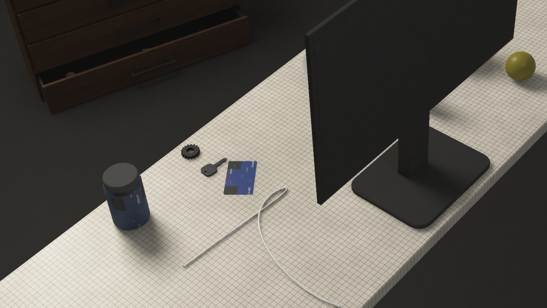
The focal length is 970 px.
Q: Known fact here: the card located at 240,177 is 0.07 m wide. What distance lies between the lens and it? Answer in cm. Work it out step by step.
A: True size ~ 7.0 cm, as given
Edges: (226, 175), (254, 179)
Size in pixels = sqrt((254 - 226)**2 + (179 - 175)**2) = 28 px
Distance = focal length * true size / size in pixels = 970 * 7.0 / 28 = 242.5 cm
